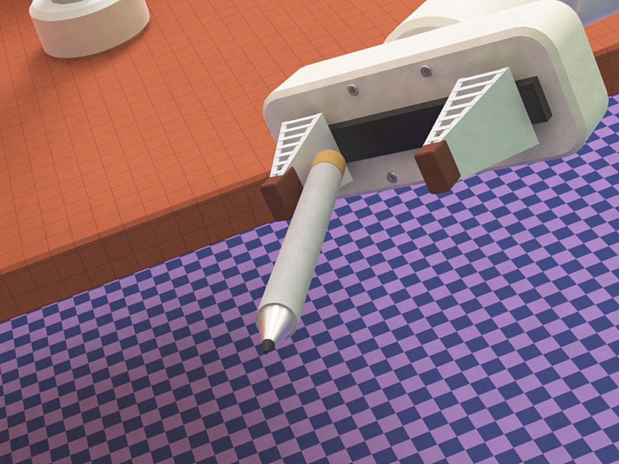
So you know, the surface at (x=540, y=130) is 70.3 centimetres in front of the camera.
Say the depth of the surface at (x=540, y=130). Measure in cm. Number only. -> 70.3
